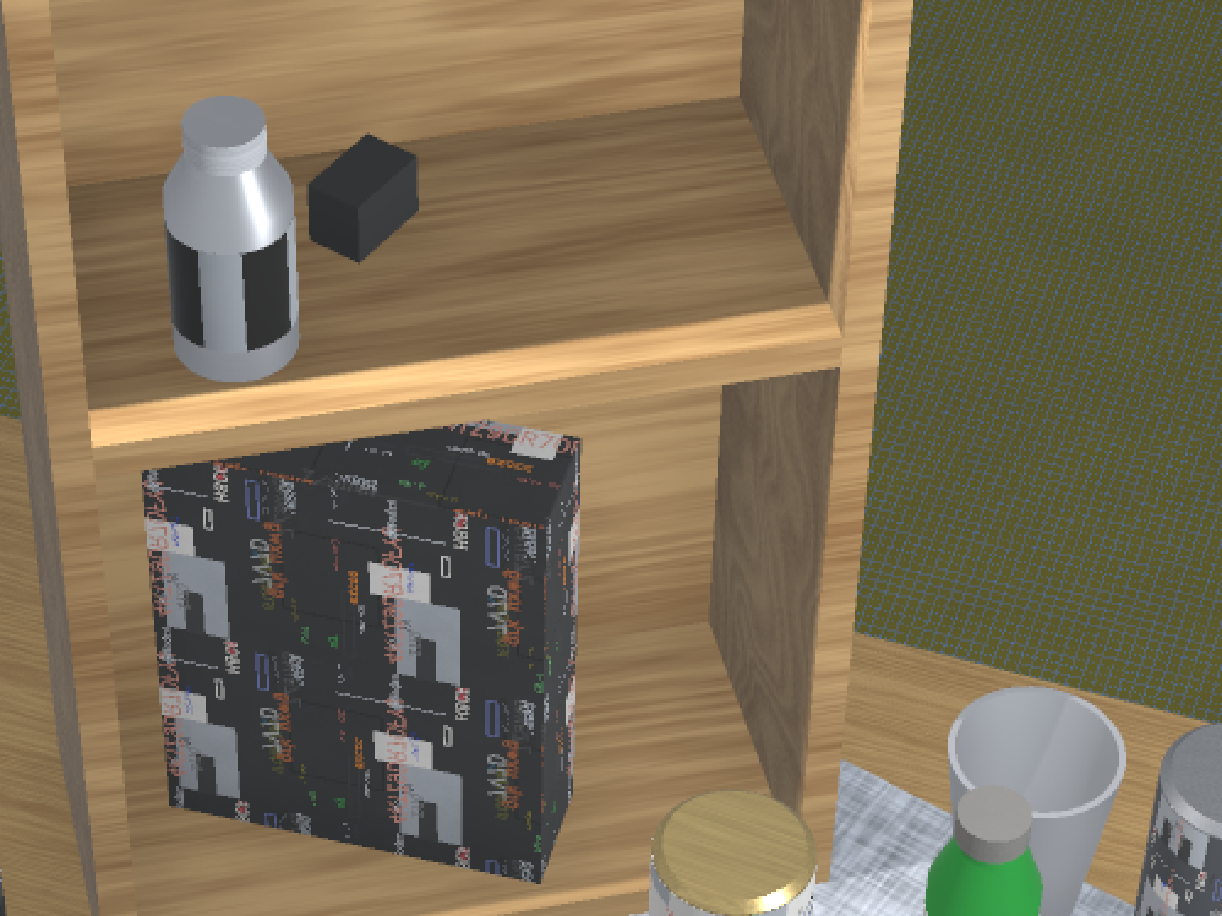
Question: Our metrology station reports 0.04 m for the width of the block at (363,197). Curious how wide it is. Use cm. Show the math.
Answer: Actual size = 4.0 cm, as given
So the width is 4.0 cm.
